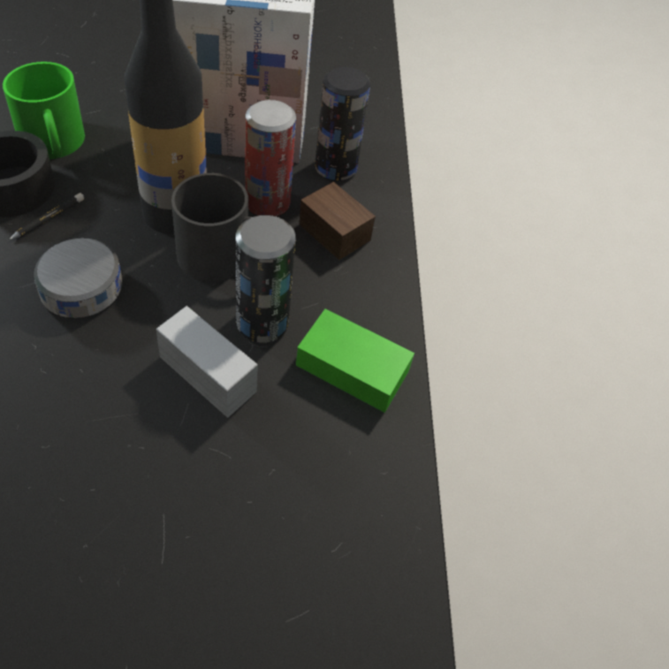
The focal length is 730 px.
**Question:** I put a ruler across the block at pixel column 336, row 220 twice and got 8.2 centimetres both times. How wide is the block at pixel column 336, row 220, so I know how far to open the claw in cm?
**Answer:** 8.2

